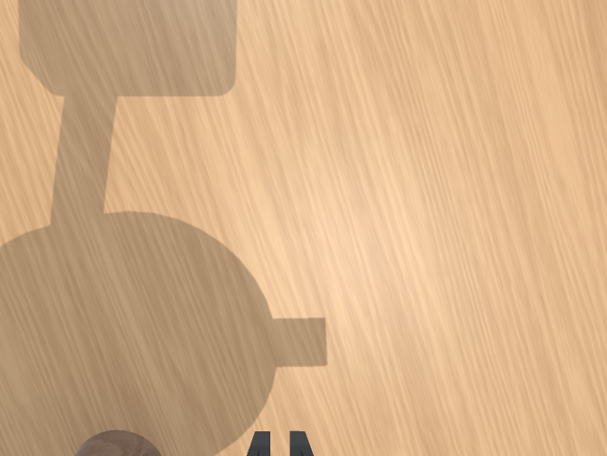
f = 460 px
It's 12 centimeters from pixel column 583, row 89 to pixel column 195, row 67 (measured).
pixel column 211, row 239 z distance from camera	14.6 centimeters
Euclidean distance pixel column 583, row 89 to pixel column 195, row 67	12 centimeters
